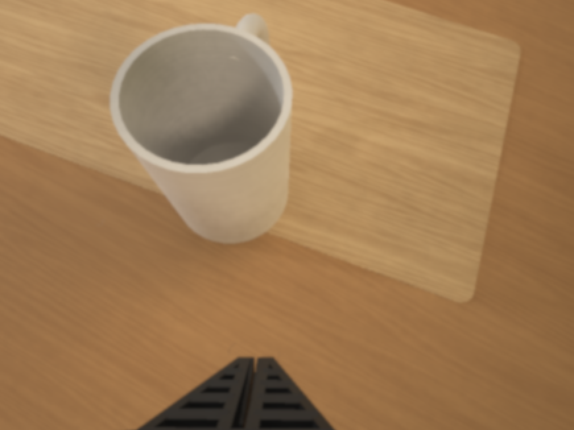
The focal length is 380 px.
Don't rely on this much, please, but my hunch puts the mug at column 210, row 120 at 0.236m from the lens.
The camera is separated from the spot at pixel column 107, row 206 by 0.226m.
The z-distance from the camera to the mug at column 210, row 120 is 0.21m.
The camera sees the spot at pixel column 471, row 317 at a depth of 0.206m.
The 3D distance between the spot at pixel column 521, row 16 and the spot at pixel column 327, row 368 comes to 0.295m.
